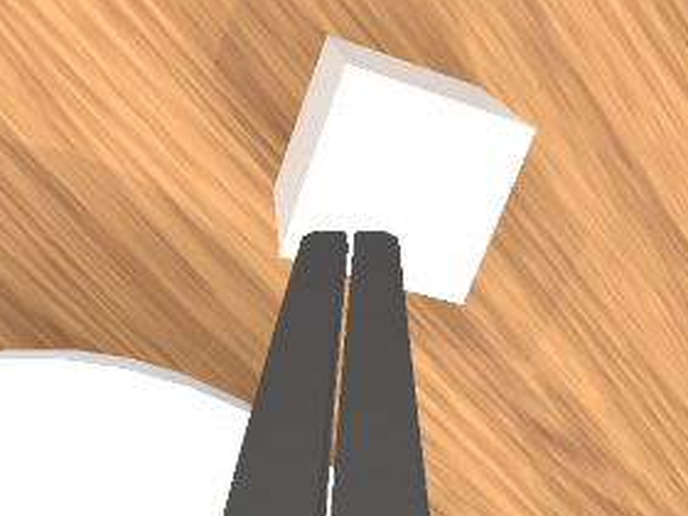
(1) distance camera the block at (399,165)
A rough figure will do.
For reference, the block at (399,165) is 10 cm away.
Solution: 10 cm
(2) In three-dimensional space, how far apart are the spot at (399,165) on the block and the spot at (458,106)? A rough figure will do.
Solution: 1 cm
